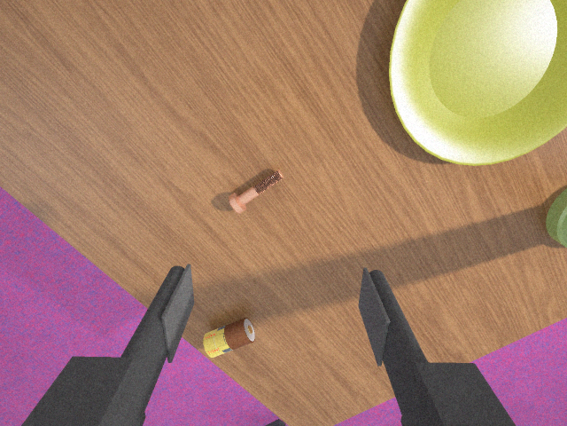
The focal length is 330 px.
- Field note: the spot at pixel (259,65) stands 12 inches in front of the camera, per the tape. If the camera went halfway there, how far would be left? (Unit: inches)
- 6 inches
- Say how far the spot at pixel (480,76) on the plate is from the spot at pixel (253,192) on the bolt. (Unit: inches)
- 9.6 inches
